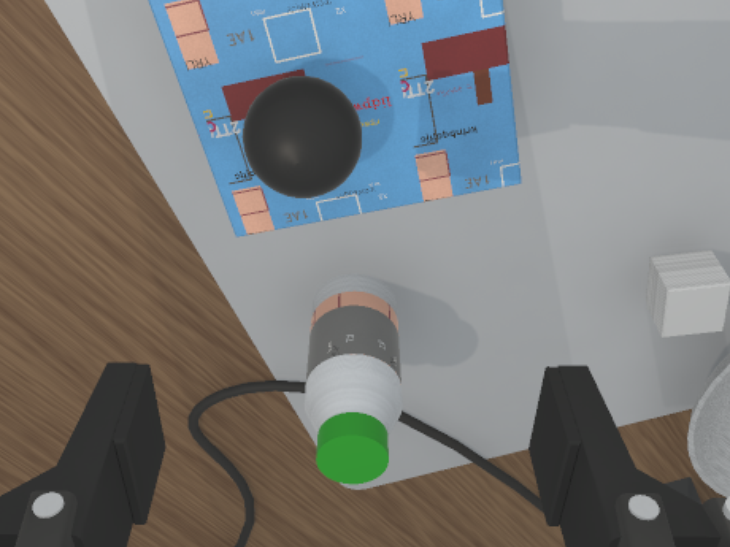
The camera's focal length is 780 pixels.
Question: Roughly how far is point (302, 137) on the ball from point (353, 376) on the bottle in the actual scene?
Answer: Approximately 12 cm.

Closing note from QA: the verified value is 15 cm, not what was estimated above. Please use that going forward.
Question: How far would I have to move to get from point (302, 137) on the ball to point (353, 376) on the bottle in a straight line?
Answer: I'll go with the given 15 cm.

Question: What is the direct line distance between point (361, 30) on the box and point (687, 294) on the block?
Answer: I get 25 cm.

